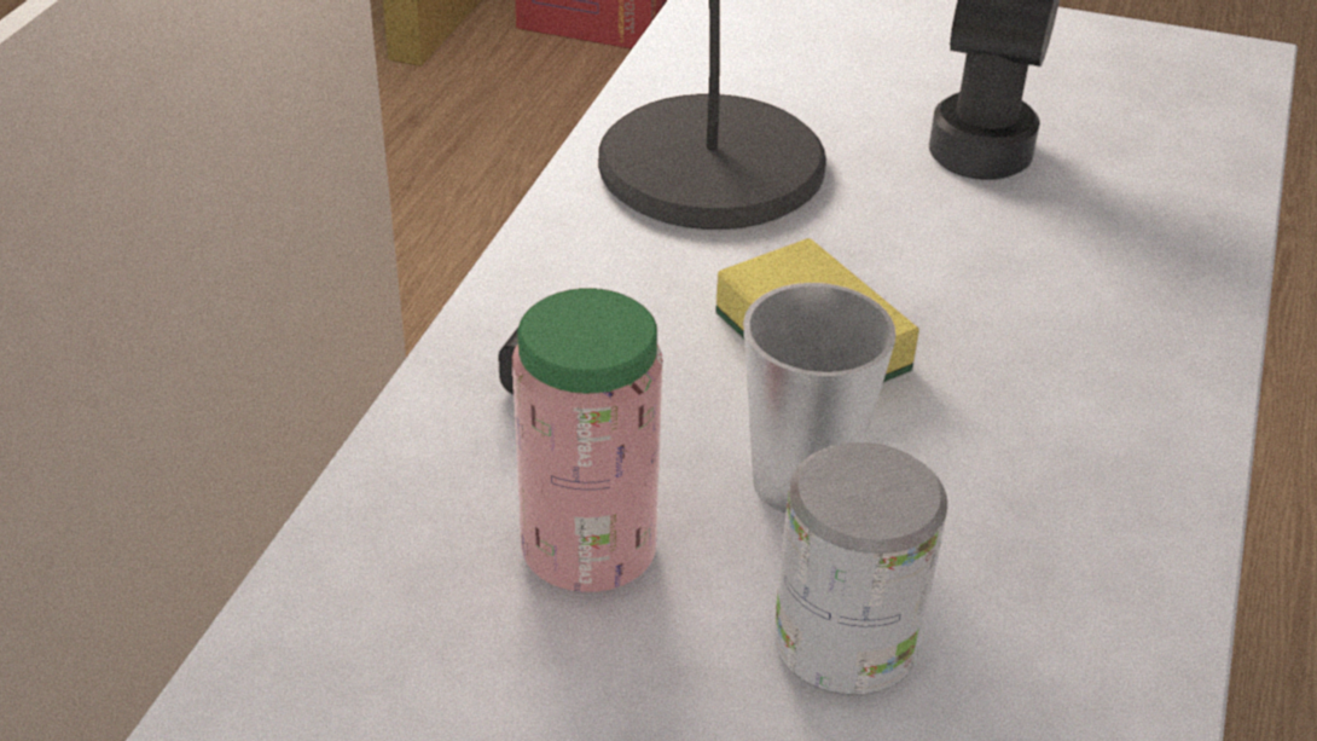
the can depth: 73.5 cm
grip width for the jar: 7.1 cm
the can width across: 7 cm
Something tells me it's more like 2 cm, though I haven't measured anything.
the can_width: 7 cm
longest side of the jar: 16.2 cm
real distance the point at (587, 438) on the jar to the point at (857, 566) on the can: 14.2 cm
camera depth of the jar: 77.3 cm
